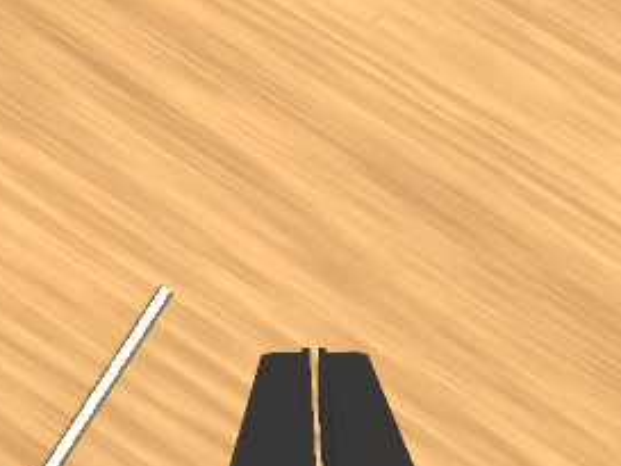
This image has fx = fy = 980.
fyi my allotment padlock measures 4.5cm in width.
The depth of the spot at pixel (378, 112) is 19.1cm.
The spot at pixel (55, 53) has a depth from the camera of 18.6cm.
